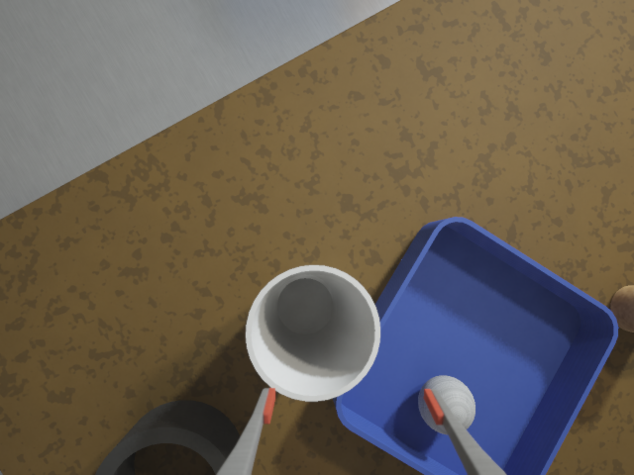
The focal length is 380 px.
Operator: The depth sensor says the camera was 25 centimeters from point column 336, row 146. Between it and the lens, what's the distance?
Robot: 25 centimeters
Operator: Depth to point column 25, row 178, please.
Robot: 80.9 centimeters
